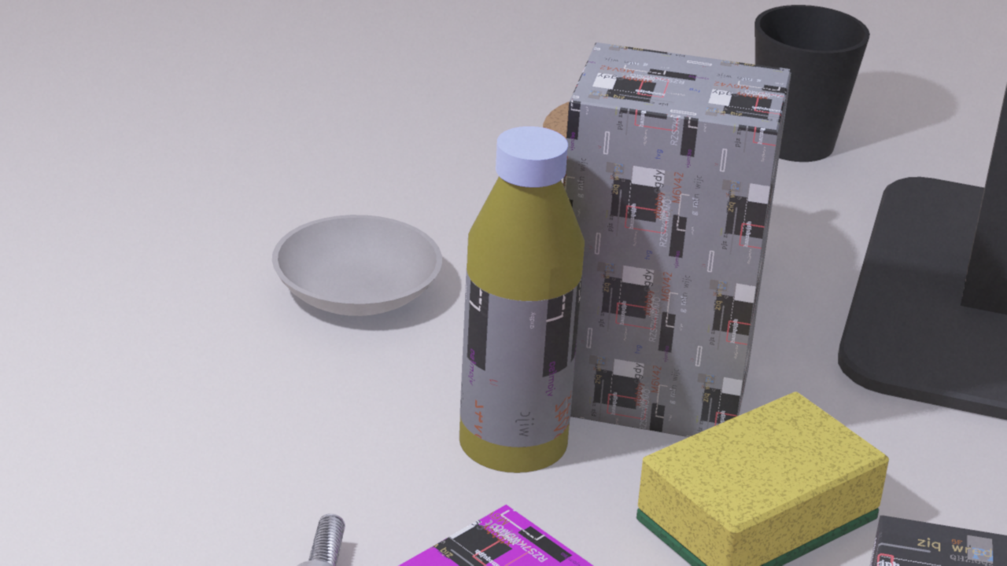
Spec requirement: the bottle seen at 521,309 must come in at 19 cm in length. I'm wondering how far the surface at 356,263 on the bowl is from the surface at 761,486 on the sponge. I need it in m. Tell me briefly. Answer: Close to 0.288 m.
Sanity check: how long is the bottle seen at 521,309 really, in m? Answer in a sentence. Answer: I make the bottle seen at 521,309 about 0.162 m.
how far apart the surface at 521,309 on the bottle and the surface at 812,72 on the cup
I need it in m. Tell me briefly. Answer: Looks like 0.35 m.
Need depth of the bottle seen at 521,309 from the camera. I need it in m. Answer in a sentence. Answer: That's 0.809 m.
